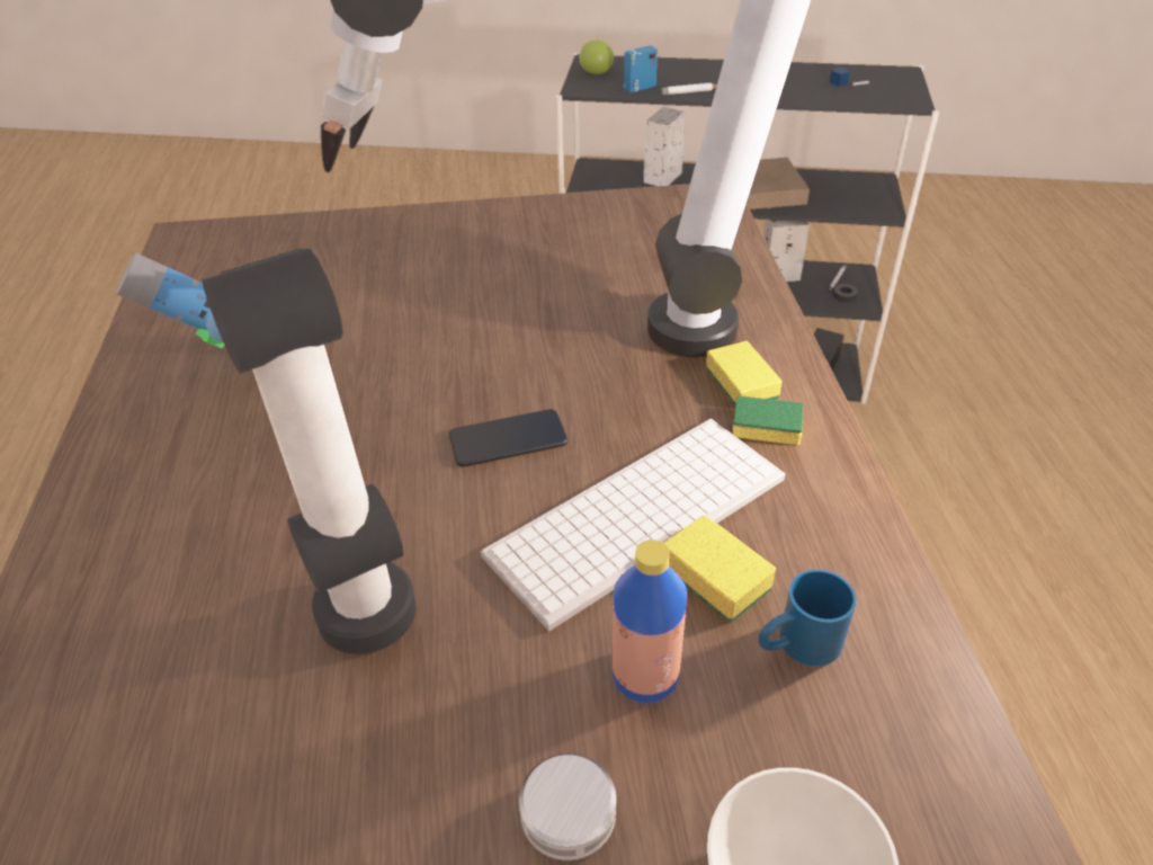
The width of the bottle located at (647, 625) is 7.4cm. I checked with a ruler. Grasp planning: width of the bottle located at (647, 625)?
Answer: 7.4cm
